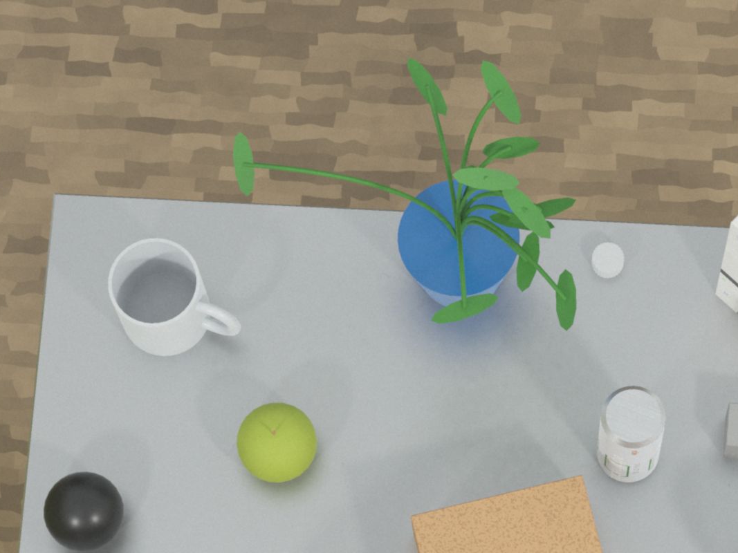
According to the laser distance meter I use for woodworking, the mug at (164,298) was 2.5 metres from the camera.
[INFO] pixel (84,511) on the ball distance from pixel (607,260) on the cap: 0.46 metres.
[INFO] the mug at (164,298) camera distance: 2.5 metres.
